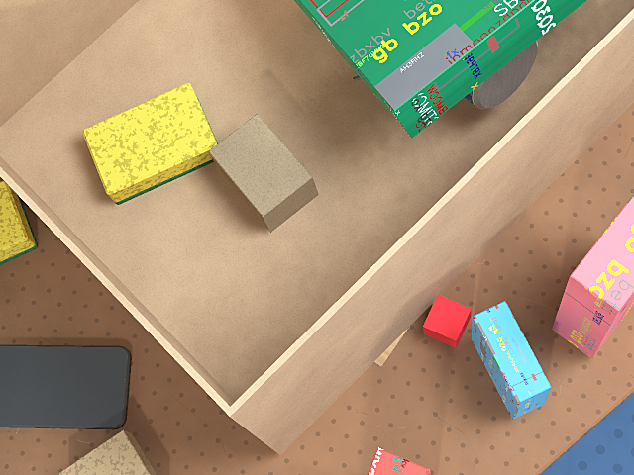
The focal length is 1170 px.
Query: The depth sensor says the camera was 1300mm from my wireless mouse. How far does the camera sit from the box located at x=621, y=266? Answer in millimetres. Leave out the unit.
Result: 793
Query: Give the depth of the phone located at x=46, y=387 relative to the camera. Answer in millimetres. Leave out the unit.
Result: 985
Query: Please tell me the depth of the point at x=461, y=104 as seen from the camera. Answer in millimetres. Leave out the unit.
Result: 1020
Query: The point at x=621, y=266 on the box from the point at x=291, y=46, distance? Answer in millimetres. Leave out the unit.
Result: 398
